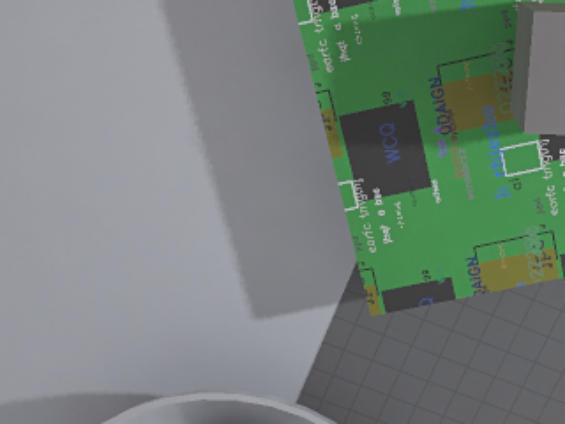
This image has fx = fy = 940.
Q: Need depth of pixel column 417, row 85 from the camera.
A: roughly 13.9 inches
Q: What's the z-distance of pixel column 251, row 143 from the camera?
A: roughly 15.7 inches
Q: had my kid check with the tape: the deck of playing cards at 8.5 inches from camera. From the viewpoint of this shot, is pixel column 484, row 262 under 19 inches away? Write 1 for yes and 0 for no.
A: 1
